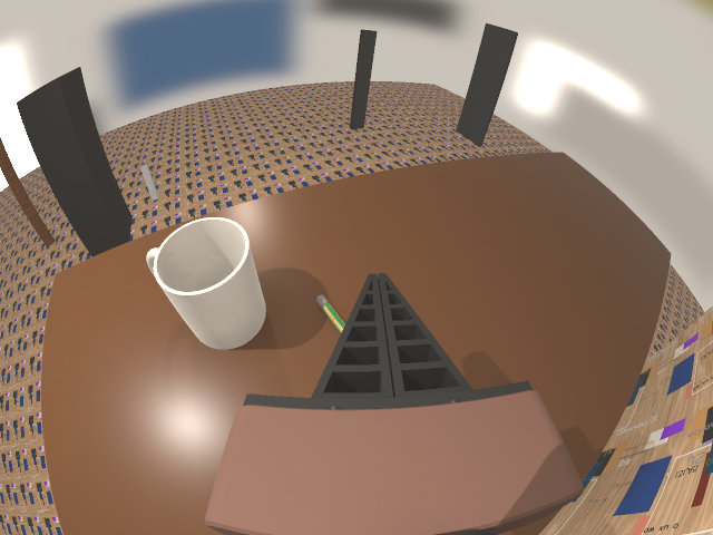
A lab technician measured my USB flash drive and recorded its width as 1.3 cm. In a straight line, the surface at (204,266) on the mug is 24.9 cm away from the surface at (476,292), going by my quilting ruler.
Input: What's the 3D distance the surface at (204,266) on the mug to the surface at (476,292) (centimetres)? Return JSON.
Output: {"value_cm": 24.9}
